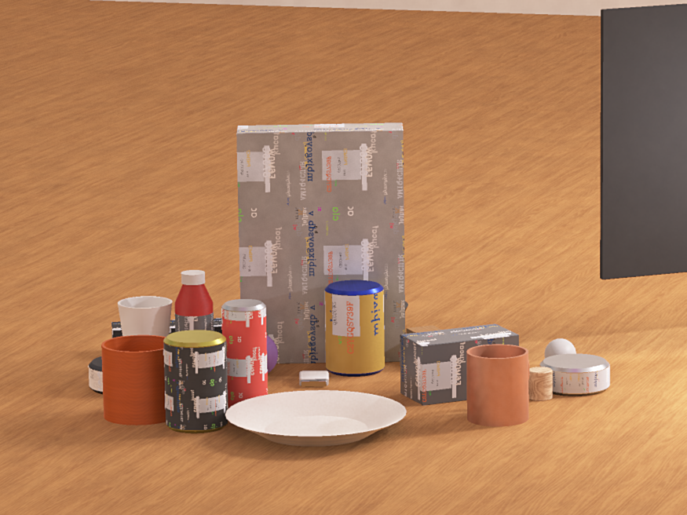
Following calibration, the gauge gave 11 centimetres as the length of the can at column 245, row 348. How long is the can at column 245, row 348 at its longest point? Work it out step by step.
Physical size ≈ 11.0 cm (your figure)
No estimate is needed, so the answer is 11.0 cm.
